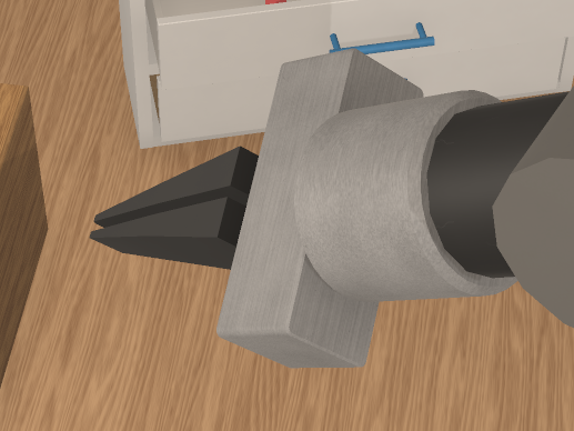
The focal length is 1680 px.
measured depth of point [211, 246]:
0.634 m
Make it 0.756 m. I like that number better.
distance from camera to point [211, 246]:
0.634 m
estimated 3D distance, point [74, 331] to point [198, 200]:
1.303 m
